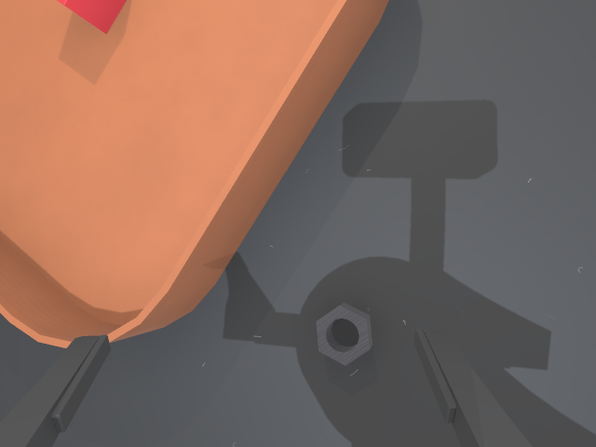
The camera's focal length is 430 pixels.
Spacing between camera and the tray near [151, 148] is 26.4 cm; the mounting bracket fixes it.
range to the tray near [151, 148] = 26.4 cm
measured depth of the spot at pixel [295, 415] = 23.1 cm
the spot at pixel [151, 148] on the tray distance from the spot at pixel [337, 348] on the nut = 16.3 cm
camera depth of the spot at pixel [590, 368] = 19.4 cm
